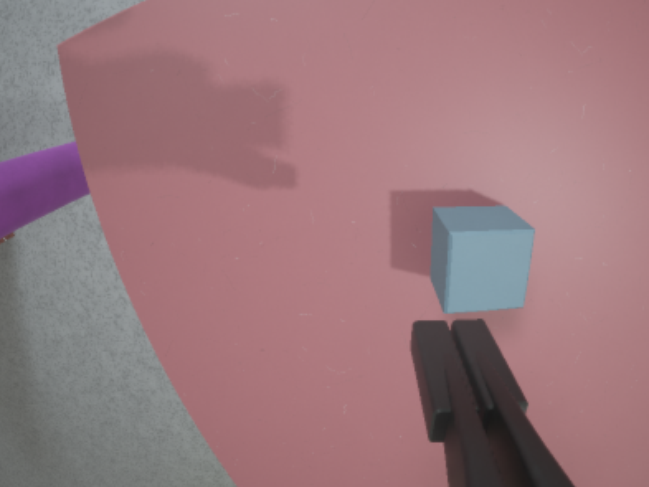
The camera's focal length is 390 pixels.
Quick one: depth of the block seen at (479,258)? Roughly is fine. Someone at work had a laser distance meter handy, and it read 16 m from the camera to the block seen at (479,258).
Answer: 16 m can't be right. It looks like about 16 centimeters.
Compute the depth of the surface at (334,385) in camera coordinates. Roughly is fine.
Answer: 24 centimeters
